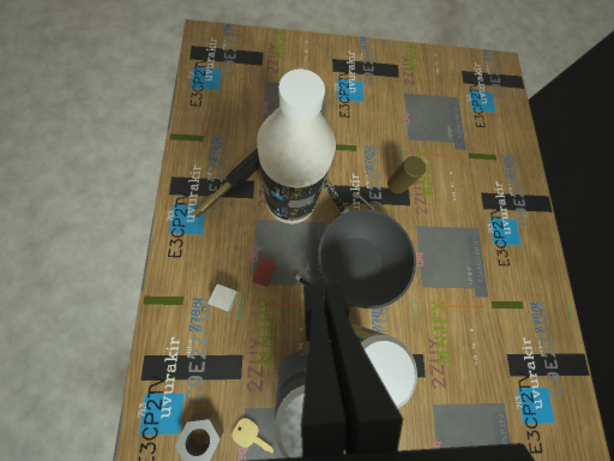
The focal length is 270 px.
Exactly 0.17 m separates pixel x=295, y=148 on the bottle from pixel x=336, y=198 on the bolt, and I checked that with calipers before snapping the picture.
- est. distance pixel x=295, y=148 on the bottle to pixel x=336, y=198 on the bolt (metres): 0.17
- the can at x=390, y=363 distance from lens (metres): 0.2
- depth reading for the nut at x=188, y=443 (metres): 0.28
